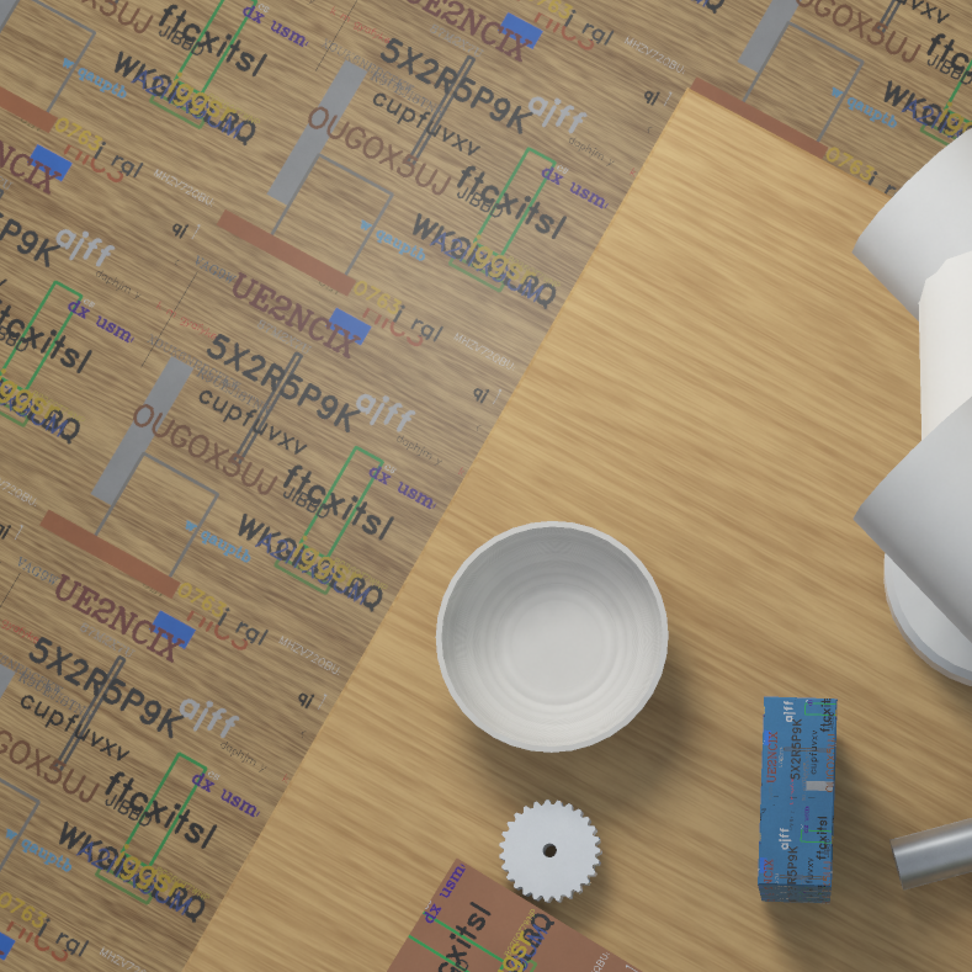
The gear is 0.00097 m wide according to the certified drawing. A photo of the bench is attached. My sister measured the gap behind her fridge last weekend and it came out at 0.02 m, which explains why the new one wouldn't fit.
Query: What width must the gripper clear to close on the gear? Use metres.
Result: I think there's been a mix-up: it looks like 0.05 m, not 0.00097 m.
